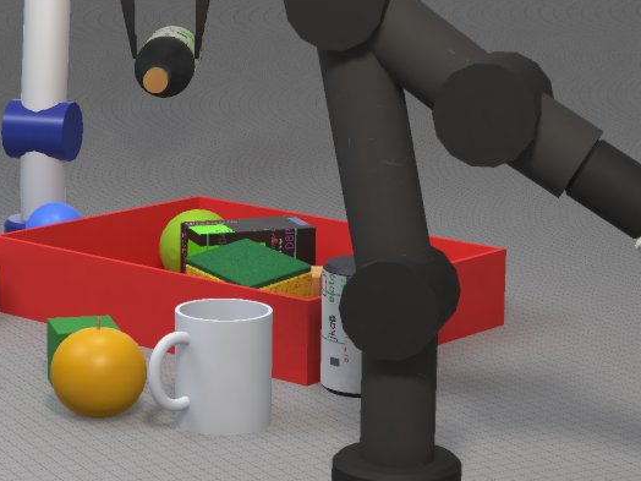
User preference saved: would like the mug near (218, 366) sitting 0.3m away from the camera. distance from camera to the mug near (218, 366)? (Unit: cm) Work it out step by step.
Physical span ≈ 10.1 cm
Opposite edges: (149, 365), (270, 367)
Span in pixels = √((270 - 149)² + (367 - 365)²) = 121 px
Focal length ≈ 2100 px
Depth = focal length · physical span / span in pixels = 2100 · 10.1 / 121 = 175.3 cm
